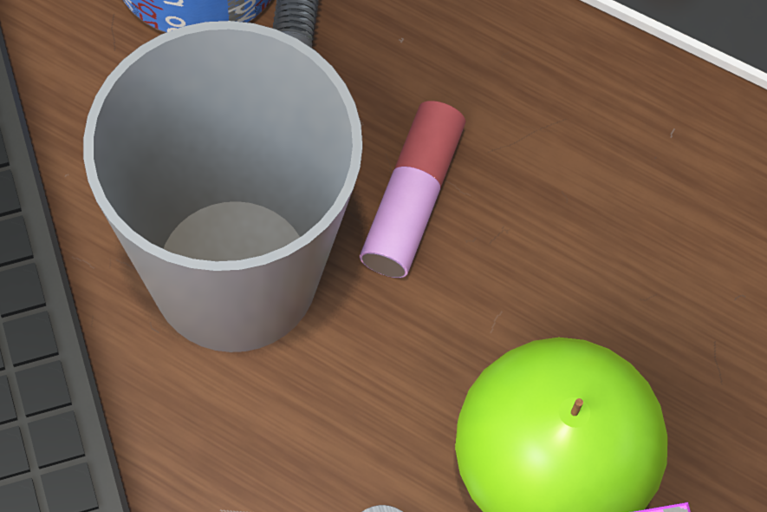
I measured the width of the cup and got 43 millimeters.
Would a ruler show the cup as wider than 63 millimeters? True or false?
False
